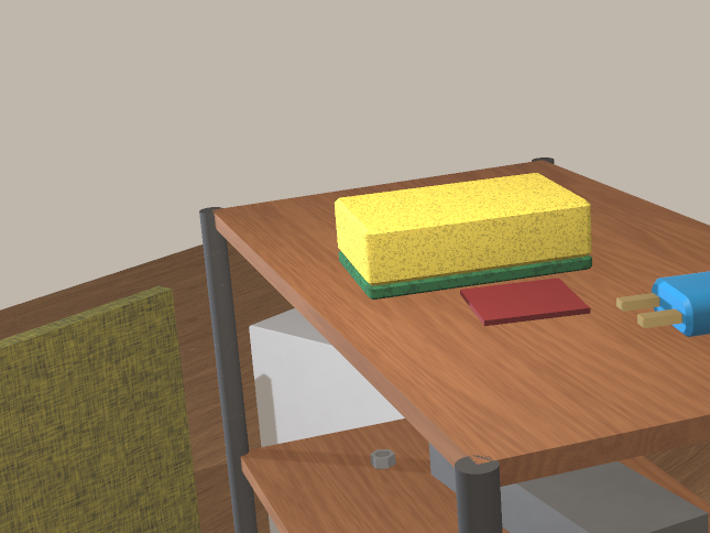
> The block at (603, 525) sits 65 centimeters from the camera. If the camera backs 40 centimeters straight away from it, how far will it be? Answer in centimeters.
That comes to 105 centimeters.
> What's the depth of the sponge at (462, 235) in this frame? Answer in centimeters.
The depth is 61 centimeters.
